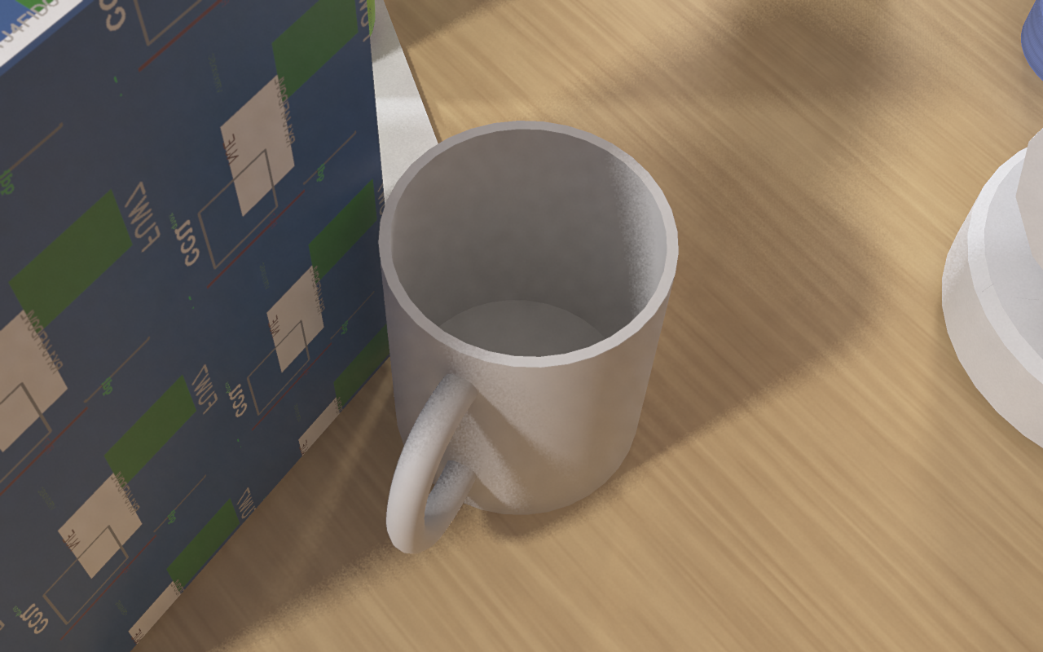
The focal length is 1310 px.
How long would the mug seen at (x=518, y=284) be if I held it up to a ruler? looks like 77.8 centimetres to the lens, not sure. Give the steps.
Depth ≈ 37.9 cm
Edge pixels: (524, 120), (536, 513)
Apparent size = sqrt((536 - 524)^2 + (513 - 120)^2) = 393 px
Real size = depth * apparent size / focal length = 37.9 * 393 / 1310 = 11.4 cm
